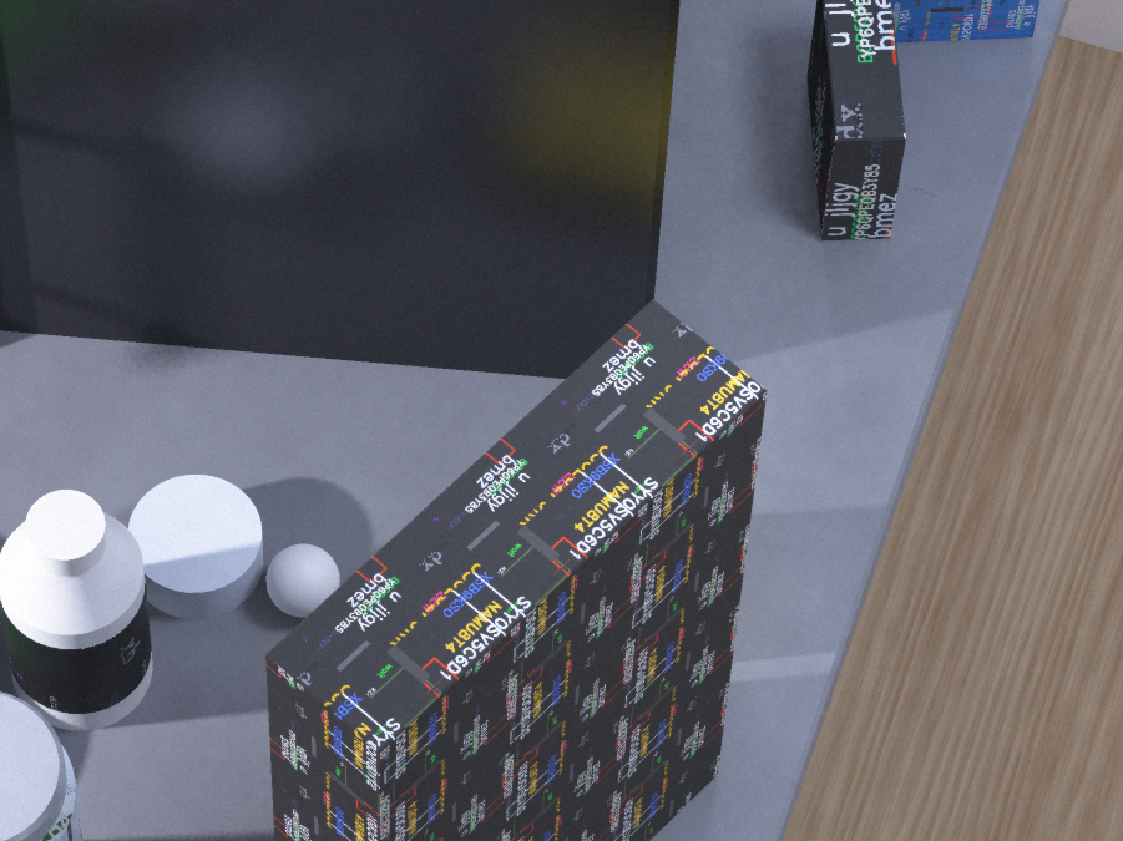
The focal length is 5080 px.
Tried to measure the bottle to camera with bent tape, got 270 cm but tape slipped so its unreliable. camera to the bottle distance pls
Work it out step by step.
Real size ~ 5.4 cm
Endpoints: (4, 619), (146, 601)
Size in the image = sqrt((146 - 4)**2 + (619 - 601)**2) = 143 px
Depth = focal length * real size / size in the image = 5080 * 5.4 / 143 = 191.8 cm
